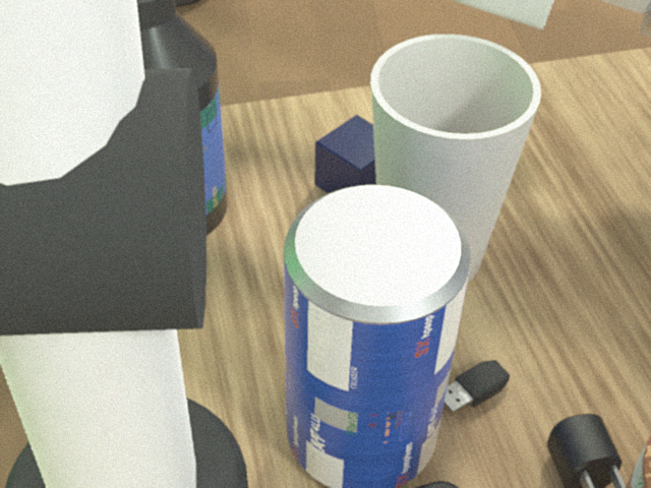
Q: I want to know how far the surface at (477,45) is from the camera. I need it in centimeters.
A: 44.9
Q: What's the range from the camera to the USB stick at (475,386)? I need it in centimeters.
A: 44
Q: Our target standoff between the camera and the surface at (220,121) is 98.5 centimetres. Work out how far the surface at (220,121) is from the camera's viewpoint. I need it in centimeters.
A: 48.1
